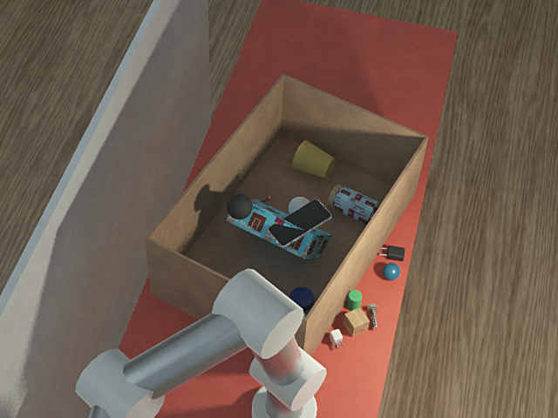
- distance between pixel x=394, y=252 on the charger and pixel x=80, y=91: 1.68 metres
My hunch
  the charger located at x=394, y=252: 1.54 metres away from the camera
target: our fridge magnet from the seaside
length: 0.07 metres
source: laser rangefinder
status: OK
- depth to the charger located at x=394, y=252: 2.37 metres
